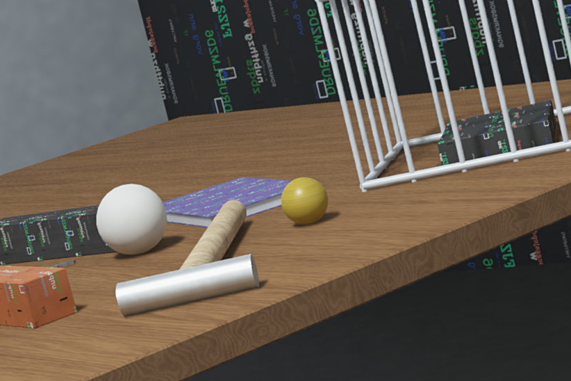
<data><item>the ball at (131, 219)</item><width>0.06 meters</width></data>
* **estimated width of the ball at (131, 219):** 0.06 meters
